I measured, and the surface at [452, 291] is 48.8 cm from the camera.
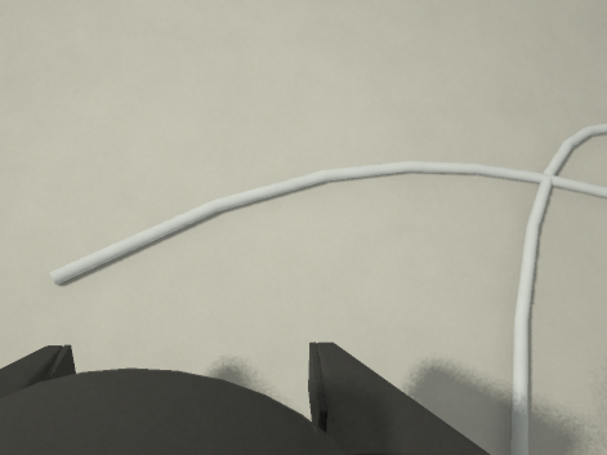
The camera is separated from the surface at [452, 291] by 48.8 cm.
